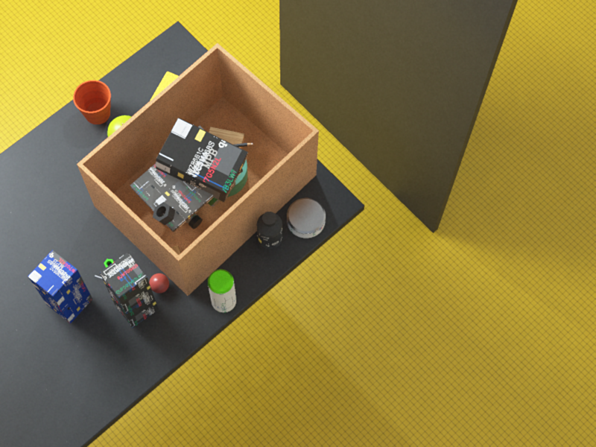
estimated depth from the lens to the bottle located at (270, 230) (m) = 2.3
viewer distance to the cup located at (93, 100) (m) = 2.5
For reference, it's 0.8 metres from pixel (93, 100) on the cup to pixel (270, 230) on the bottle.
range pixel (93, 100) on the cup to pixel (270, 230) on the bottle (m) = 0.8
